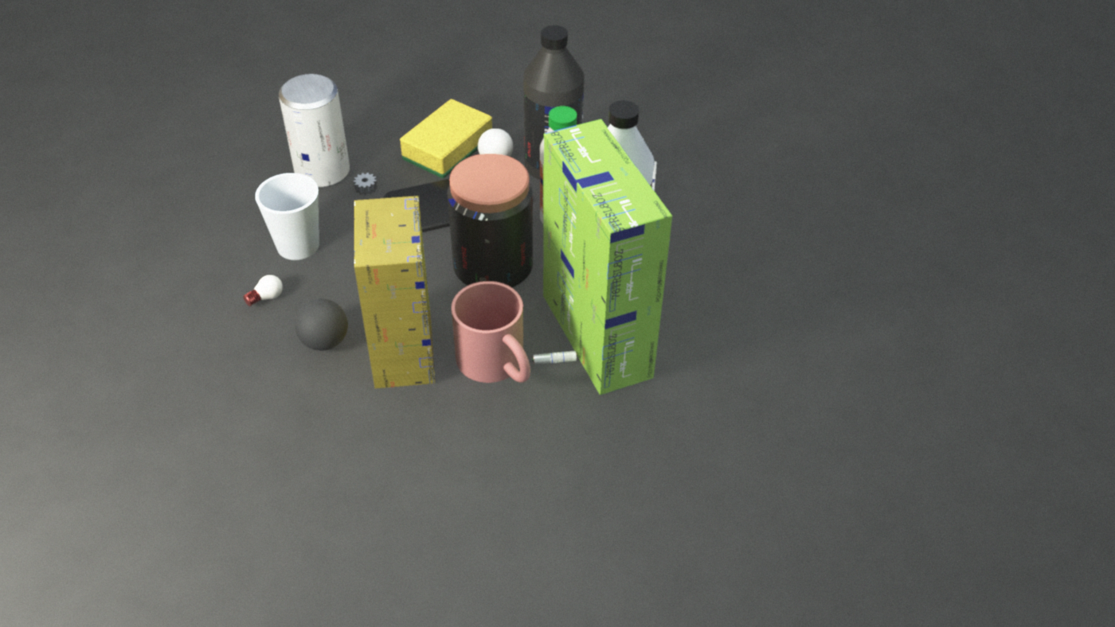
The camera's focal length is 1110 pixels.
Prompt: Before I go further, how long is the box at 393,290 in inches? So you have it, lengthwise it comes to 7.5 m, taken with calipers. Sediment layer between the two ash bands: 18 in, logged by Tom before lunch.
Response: Roughly 7.5 in. The 7.5 m figure must have the wrong number or unit.

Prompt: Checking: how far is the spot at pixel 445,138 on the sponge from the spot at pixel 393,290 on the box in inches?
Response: 14.9 in.

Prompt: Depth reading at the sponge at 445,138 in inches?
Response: 53.3 in.

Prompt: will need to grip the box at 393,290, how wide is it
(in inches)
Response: 2.4 in.

